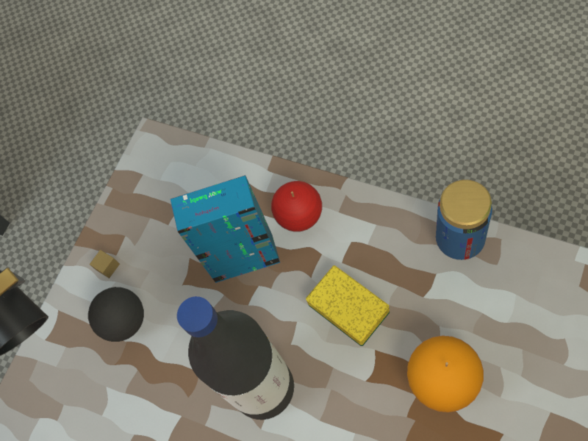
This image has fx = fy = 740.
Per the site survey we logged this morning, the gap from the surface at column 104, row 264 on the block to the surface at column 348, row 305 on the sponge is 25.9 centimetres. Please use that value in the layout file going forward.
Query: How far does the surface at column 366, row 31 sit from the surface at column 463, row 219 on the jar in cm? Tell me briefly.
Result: 101.1 centimetres
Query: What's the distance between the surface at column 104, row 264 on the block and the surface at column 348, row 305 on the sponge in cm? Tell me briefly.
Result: Straight line: 25.9 centimetres.
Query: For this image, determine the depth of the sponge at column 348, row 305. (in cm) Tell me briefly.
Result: It's 71.7 centimetres away.
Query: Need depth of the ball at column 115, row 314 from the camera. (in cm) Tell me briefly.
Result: 71.6 centimetres from the camera.
